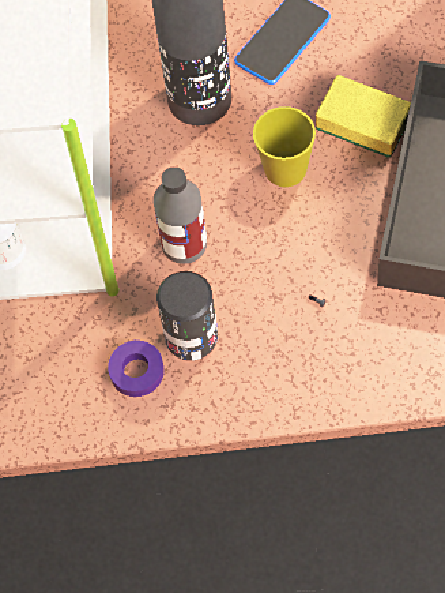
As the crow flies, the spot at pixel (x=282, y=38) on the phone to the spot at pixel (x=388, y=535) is 3.5 ft.
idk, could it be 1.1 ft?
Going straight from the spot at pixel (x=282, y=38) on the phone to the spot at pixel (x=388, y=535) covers 3.5 ft.
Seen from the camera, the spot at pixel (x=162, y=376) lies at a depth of 6.3 ft.
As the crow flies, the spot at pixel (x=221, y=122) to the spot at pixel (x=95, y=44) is 0.7 ft.
